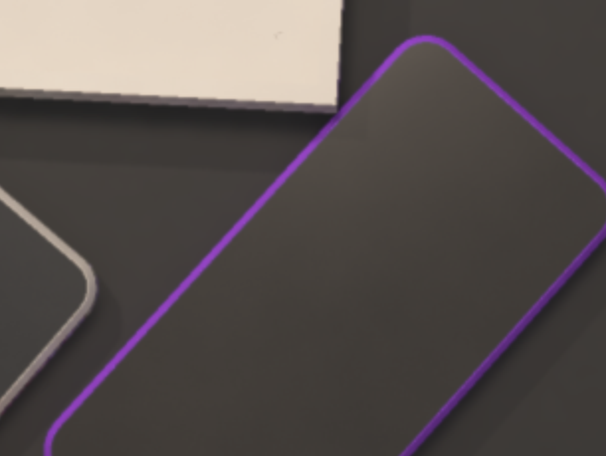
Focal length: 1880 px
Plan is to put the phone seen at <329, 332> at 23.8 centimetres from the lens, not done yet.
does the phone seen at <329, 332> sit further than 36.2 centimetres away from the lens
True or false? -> true
